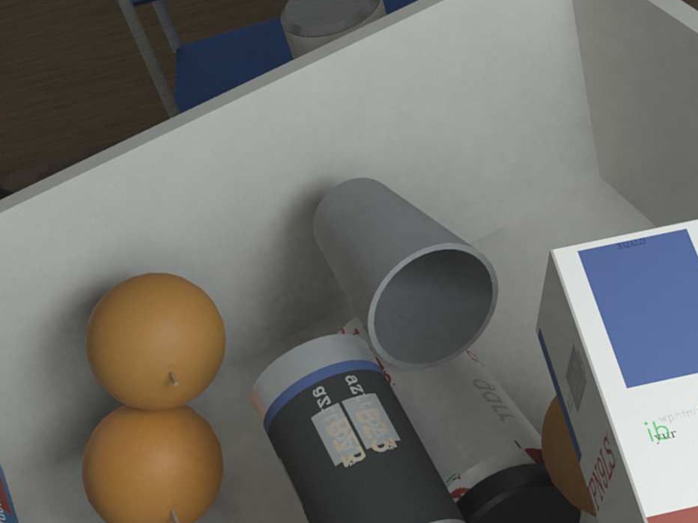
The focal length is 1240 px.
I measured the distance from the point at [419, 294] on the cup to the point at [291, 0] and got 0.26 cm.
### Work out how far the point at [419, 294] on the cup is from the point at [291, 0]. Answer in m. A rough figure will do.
Roughly 0.26 m. The 0.26 cm figure must have the wrong number or unit.

